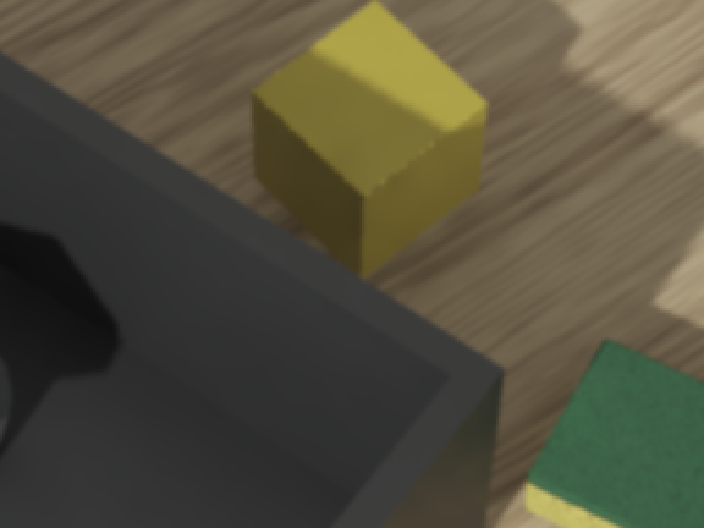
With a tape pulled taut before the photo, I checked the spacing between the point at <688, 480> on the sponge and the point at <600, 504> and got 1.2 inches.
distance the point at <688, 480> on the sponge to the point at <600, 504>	1.2 inches.
